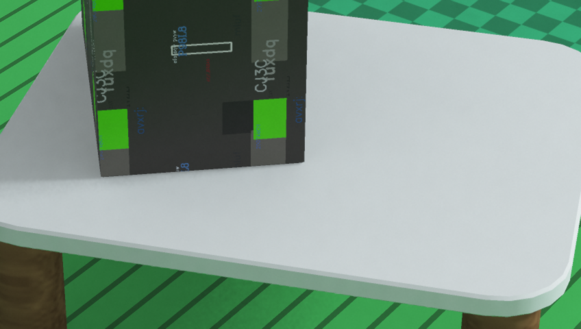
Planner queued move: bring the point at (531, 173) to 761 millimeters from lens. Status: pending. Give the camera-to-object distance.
639 millimeters

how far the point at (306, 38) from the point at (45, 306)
124 millimeters

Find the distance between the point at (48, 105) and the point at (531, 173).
169 millimeters

